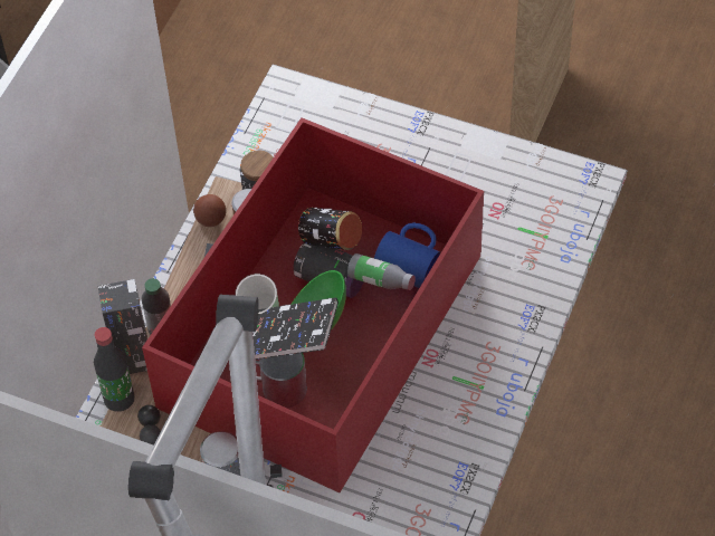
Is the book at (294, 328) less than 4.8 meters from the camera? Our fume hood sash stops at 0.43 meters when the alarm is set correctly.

Yes.

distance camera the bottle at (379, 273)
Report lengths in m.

3.64

